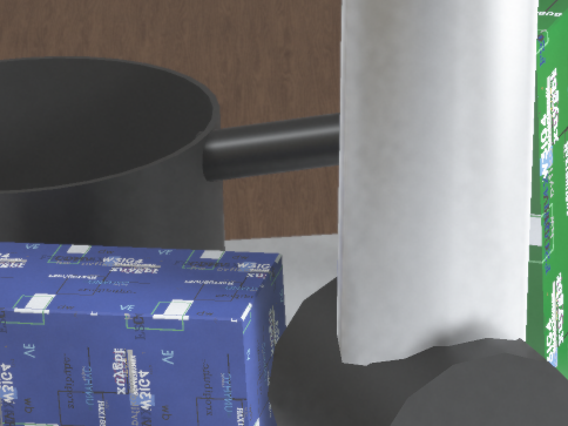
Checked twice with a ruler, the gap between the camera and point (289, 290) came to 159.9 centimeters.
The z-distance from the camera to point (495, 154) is 102.9 centimeters.
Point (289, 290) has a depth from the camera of 159.9 centimeters.
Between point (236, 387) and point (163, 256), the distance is 8.5 centimeters.
